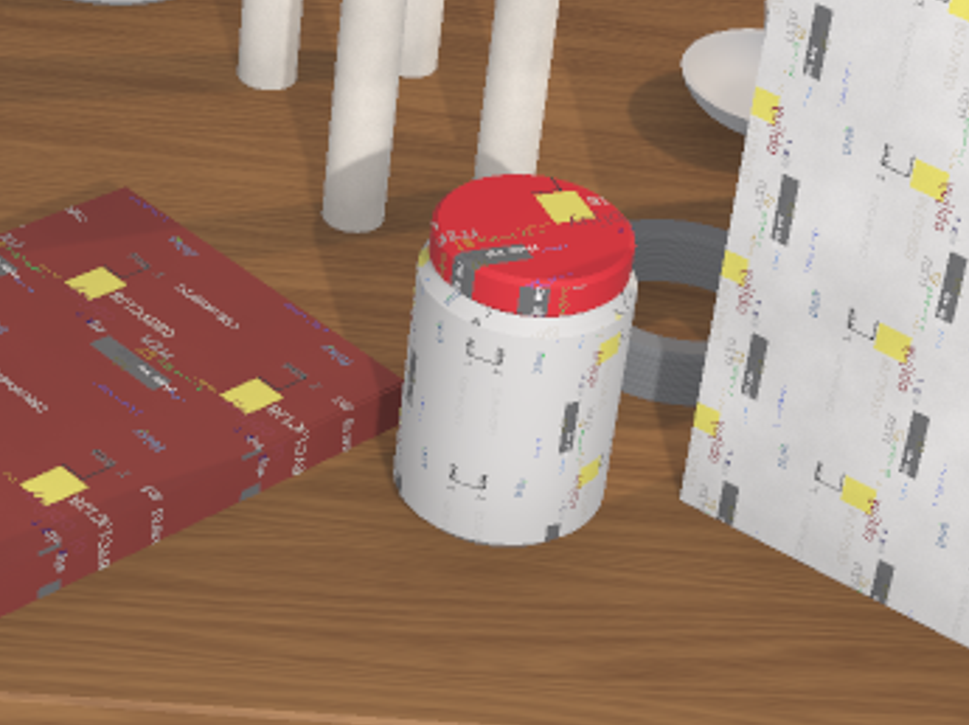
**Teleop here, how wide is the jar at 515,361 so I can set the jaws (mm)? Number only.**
74

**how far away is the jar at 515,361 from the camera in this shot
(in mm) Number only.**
1025

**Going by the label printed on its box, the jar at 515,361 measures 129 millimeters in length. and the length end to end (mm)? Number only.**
129

